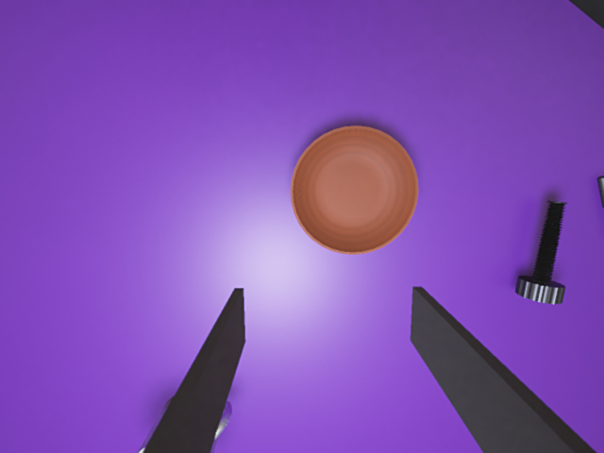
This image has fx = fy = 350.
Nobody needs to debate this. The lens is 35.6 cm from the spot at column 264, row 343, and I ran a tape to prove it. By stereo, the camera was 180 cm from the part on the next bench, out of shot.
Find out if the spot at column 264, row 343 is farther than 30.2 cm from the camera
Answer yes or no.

Yes

